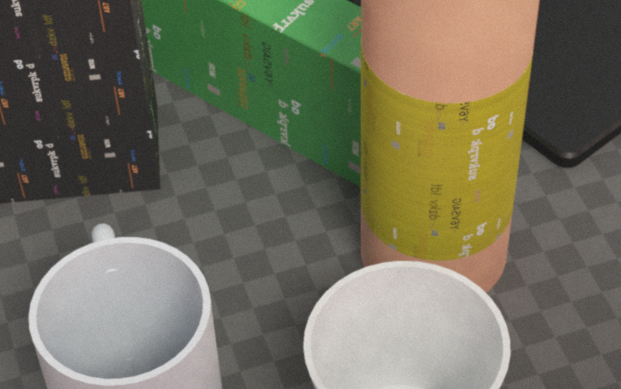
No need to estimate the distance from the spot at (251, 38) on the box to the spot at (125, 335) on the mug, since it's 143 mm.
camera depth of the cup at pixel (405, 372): 563 mm
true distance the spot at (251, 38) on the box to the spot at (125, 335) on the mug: 143 mm
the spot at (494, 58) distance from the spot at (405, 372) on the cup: 139 mm
